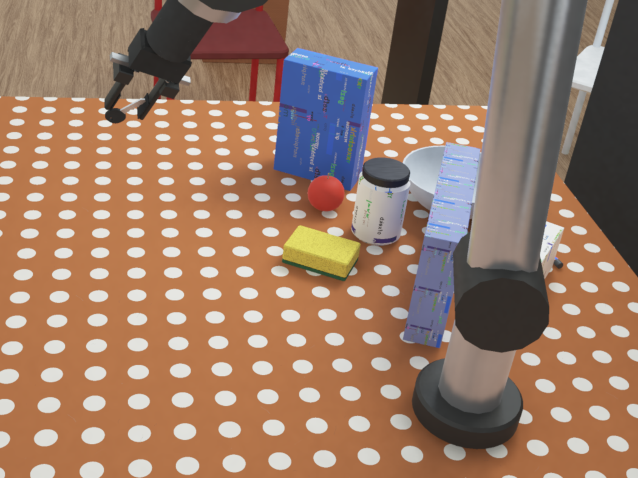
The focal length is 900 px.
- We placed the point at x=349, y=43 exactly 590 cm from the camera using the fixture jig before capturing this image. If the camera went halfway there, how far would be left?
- Going by the figure you gave, it's 295 cm.
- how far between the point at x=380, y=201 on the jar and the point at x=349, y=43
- I get 424.5 cm.
